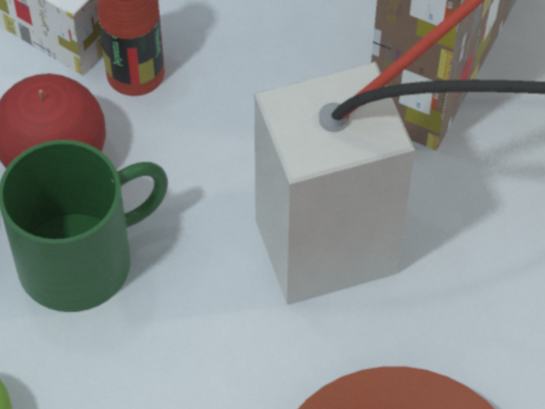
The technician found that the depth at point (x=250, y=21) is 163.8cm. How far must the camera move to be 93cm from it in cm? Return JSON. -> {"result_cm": 70.8}
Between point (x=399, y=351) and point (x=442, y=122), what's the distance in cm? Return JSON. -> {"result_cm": 22.7}
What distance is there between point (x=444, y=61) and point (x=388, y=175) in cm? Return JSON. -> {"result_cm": 16}
